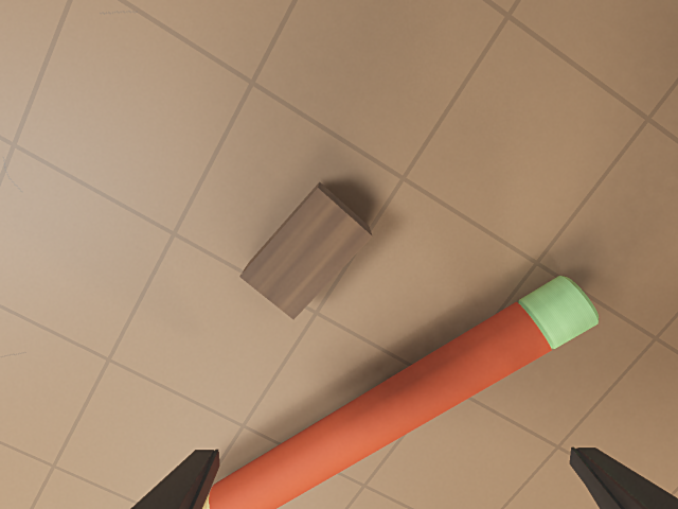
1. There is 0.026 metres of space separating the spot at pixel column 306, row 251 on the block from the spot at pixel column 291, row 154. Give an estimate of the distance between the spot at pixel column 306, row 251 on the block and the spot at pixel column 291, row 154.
0.026 metres
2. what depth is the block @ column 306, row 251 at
~0.107 metres
